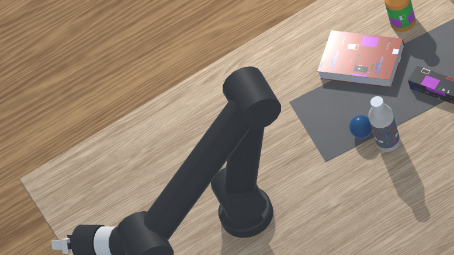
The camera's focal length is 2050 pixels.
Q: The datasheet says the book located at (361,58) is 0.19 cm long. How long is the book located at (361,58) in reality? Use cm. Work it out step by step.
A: 0.19 cm can't be right, so I'll go by the picture.
Distance ≈ 502.3 cm
Edges: (323, 54), (399, 63)
Size in the image = √((399 - 323)² + (63 - 54)²) = 77 px
Physical size = distance · size in the image / focal length = 502.3 · 77 / 2050 = 18.9 cm
